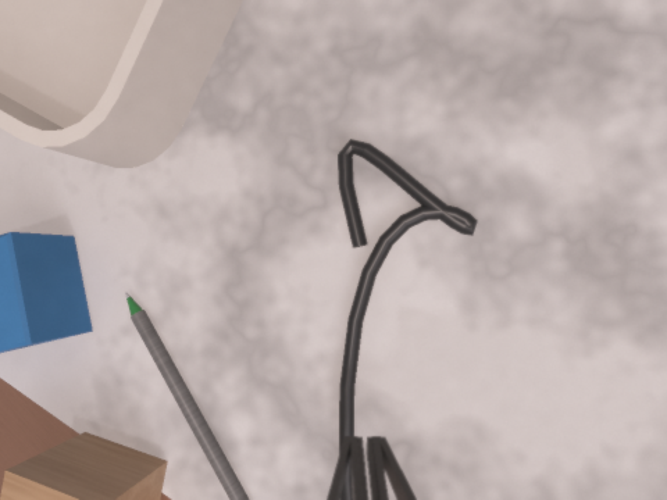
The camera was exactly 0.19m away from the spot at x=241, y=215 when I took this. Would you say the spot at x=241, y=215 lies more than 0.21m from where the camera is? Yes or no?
no
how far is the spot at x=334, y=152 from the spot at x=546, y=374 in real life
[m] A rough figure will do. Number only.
0.1
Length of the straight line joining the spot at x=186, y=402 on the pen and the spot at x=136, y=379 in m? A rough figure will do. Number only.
0.03
